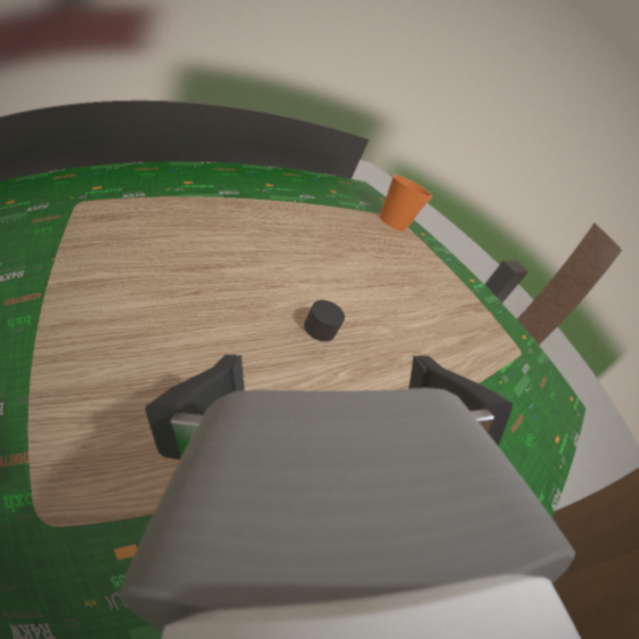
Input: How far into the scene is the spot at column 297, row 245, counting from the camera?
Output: 37.4 cm
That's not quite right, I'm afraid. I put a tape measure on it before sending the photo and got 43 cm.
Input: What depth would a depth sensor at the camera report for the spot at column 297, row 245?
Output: 43 cm
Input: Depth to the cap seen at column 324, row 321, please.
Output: 29.6 cm
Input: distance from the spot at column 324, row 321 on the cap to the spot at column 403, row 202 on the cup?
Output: 41.7 cm
